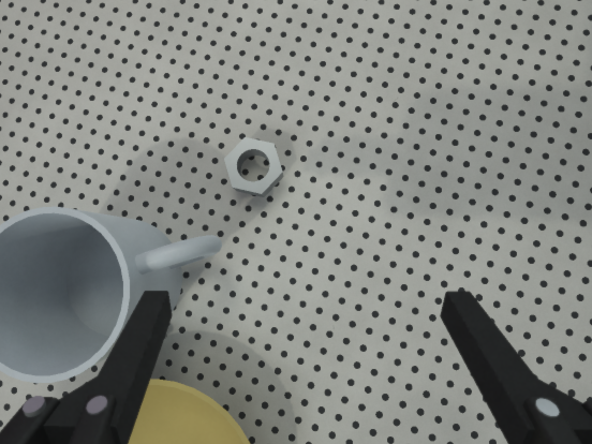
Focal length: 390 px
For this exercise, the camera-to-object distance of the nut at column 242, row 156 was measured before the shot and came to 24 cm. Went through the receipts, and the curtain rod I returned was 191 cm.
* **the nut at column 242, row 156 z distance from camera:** 24 cm
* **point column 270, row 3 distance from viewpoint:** 25.8 cm
